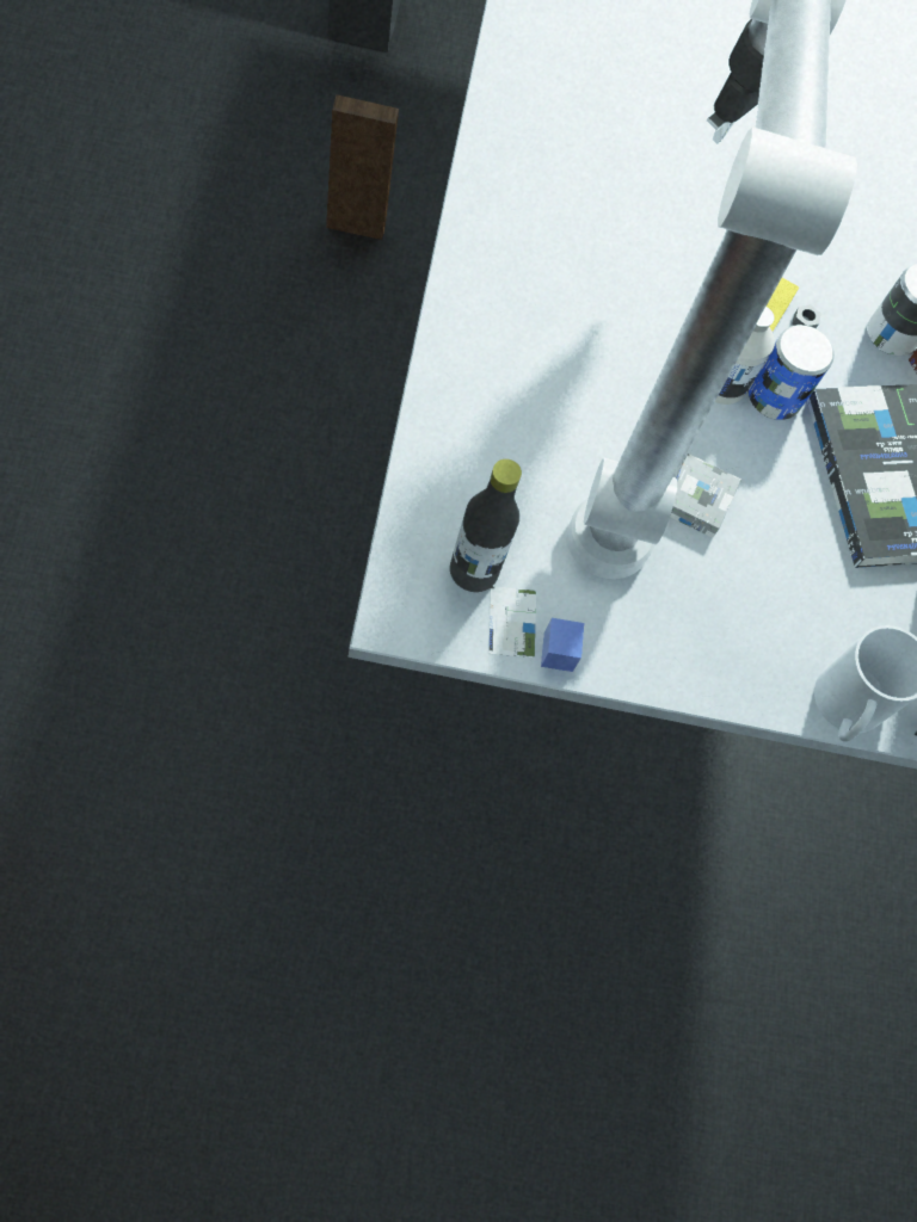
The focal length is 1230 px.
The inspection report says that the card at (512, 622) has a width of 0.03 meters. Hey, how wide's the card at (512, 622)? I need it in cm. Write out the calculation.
Actual span = 3.0 cm (given)
So the width is 3.0 cm.
